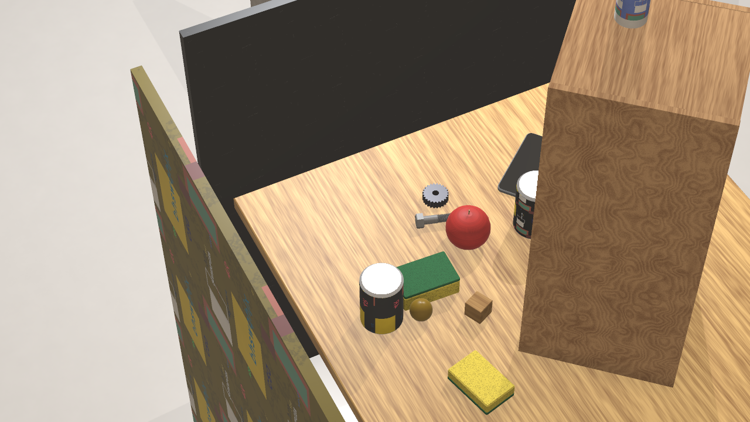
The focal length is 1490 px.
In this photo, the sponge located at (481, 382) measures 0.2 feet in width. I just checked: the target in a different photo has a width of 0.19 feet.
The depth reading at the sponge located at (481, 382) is 7.1 feet.
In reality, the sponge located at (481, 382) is 0.2 feet wide.
